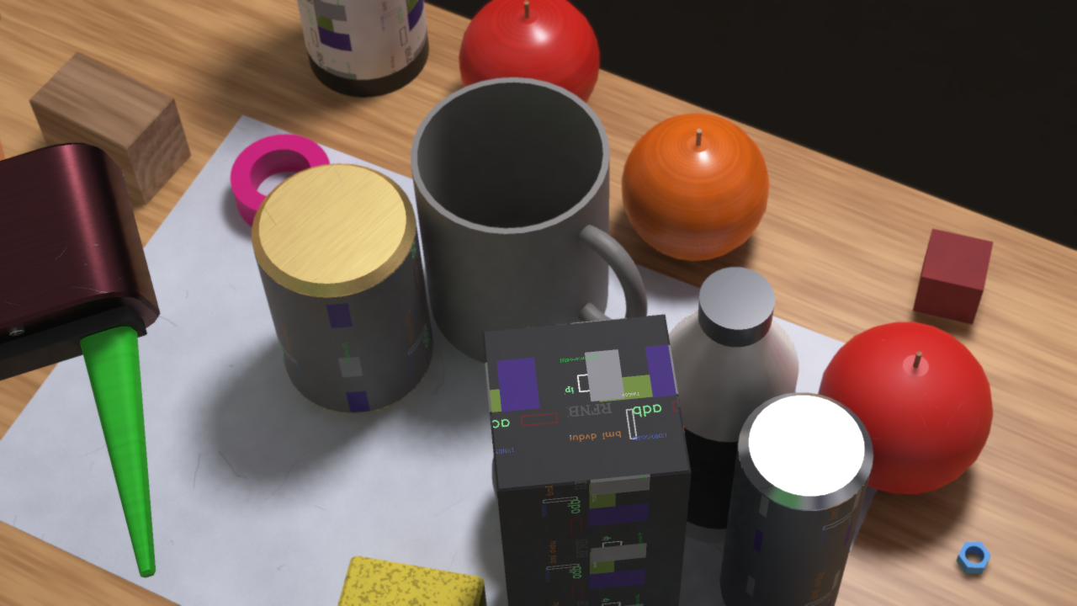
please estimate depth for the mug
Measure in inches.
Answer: 35.3 inches.
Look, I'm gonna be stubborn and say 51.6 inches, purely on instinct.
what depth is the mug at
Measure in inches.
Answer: 35.3 inches.
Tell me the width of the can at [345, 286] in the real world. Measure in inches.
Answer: 2.8 inches.
